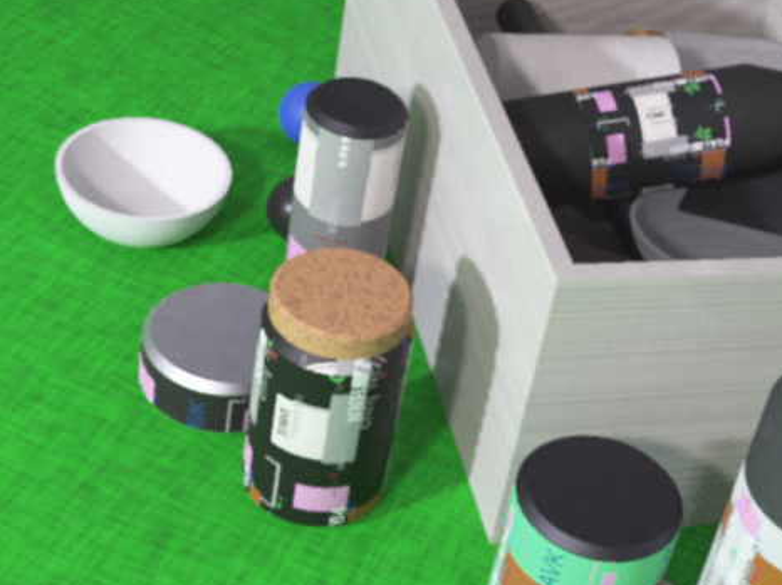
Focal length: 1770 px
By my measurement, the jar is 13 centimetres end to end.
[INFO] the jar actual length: 13 centimetres
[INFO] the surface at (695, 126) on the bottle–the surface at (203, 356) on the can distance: 27 centimetres
